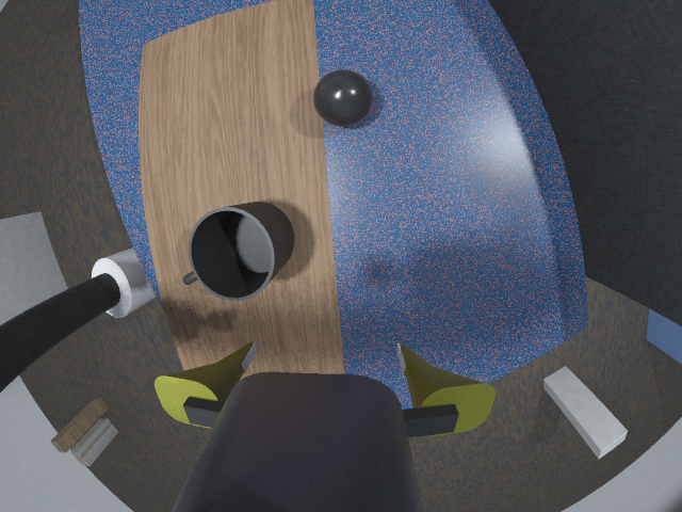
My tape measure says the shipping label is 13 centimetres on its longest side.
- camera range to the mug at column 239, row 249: 31.2 centimetres
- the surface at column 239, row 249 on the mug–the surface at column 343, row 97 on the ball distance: 19.4 centimetres
